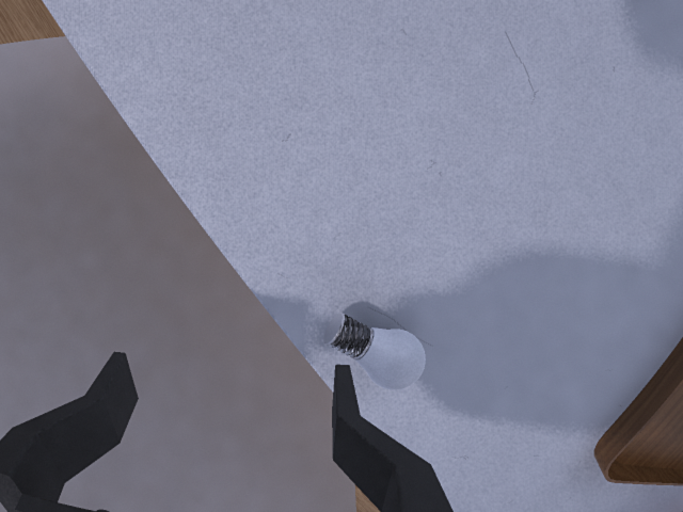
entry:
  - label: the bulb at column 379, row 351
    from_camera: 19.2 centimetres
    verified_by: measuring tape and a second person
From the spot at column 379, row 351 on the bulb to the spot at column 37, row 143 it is 57.9 centimetres.
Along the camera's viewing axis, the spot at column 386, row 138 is 17.2 centimetres out.
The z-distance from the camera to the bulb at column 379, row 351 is 19.2 centimetres.
